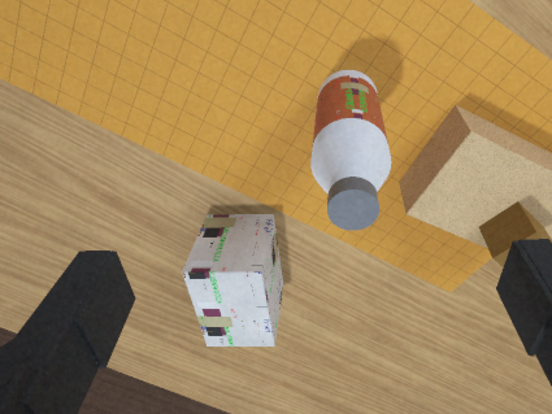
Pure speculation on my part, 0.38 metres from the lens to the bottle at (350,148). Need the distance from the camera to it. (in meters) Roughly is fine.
0.25
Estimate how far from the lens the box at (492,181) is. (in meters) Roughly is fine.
0.33
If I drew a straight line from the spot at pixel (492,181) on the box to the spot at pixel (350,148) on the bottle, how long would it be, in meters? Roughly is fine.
0.16
